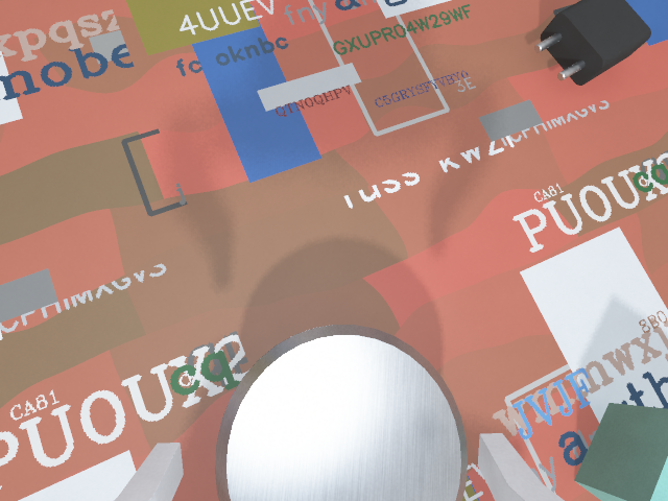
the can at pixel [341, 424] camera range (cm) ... 14.4
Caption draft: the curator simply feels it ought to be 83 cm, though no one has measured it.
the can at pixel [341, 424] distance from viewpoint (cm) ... 14.4
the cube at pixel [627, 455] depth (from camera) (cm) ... 16.8
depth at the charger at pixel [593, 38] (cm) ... 21.9
